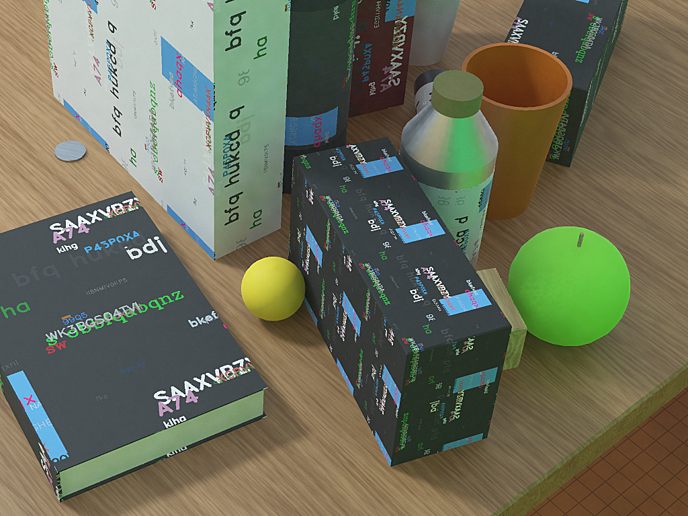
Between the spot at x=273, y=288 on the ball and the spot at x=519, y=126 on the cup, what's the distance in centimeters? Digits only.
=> 18.8
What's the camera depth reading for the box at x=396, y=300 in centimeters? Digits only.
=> 73.3
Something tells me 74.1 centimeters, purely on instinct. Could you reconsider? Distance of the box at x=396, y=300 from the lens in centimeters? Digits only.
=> 73.3
